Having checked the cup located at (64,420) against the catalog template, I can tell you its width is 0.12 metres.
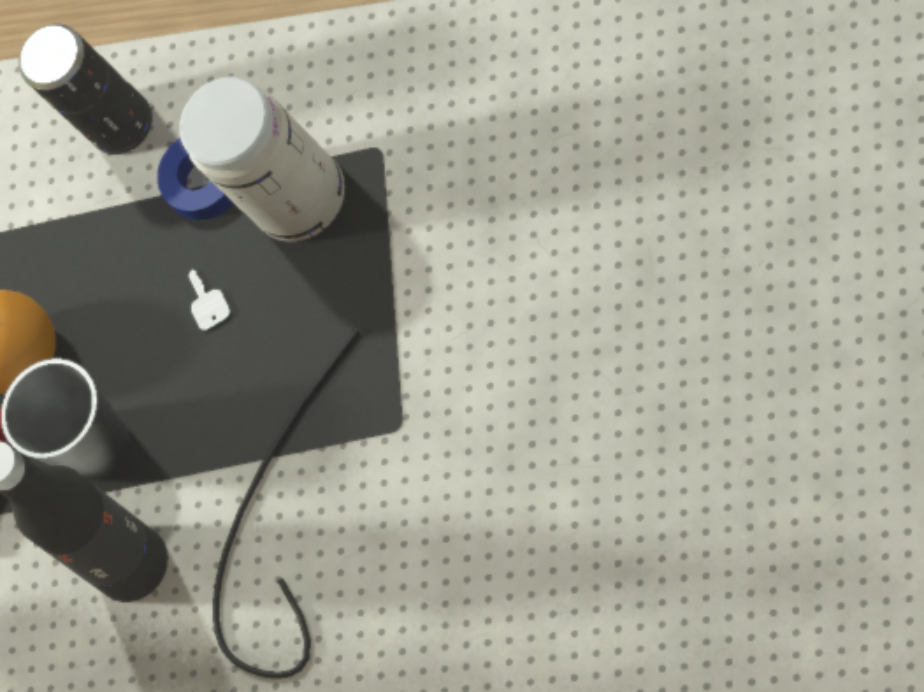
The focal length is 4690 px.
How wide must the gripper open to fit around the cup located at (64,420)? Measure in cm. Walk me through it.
Actual size: about 12.0 cm, as given
No estimate is needed, so the answer is 12.0 cm.
